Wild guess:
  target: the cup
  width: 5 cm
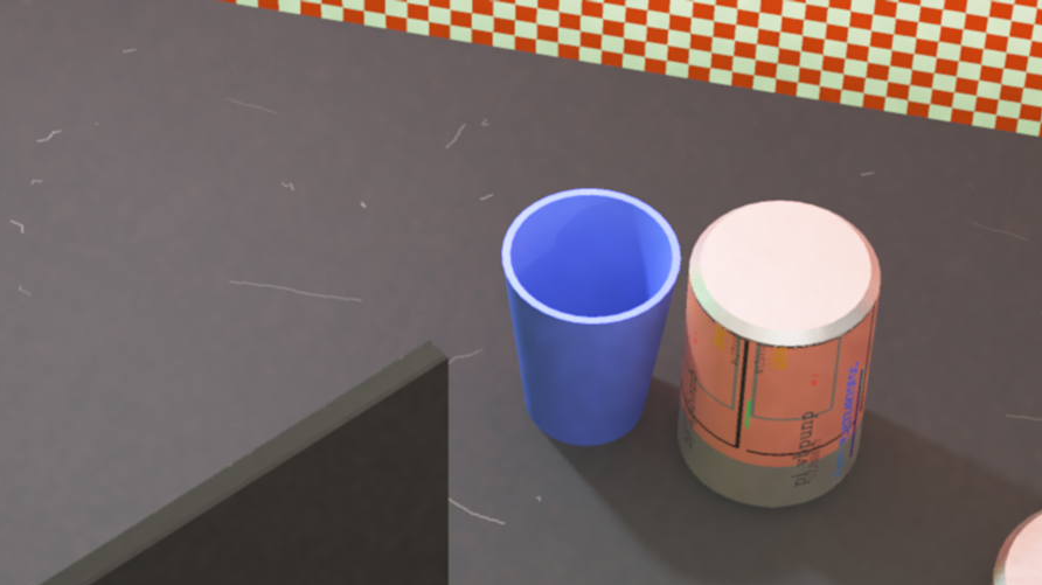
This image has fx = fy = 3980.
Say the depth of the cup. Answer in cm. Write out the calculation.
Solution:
True span ≈ 6.3 cm
Opposite edges: (508, 296), (661, 335)
Span in pixels = √((661 − 508)² + (335 − 296)²) = 158 px
Depth = focal length × true span ÷ span in pixels = 3980 × 6.3 ÷ 158 = 158.7 cm
